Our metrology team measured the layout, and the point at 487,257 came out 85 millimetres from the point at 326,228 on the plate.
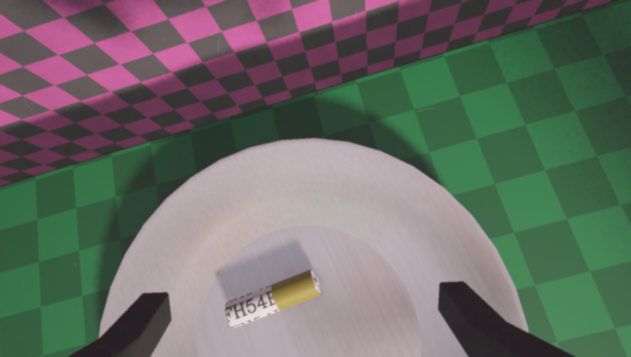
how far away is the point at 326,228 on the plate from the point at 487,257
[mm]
85 millimetres
